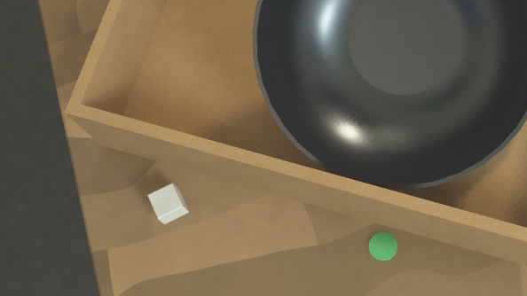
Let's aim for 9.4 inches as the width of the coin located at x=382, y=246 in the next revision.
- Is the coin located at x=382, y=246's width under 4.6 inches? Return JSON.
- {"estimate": true}
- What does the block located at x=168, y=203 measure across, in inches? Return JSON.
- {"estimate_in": 0.8}
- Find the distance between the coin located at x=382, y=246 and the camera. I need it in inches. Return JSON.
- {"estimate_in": 24.1}
